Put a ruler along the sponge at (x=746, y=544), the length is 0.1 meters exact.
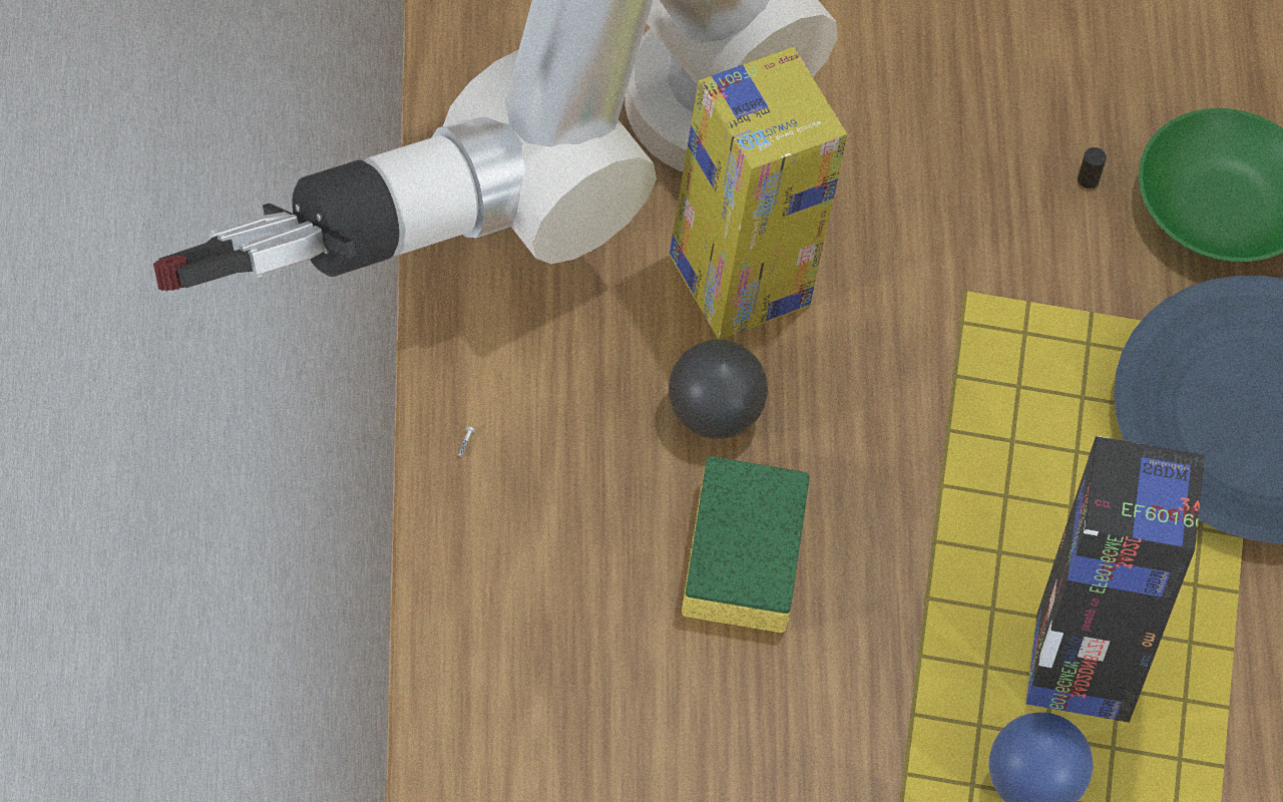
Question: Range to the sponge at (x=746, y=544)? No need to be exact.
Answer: roughly 2.7 meters

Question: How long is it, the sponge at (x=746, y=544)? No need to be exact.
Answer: 0.1 meters

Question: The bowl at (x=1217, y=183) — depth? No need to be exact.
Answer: roughly 2.9 meters

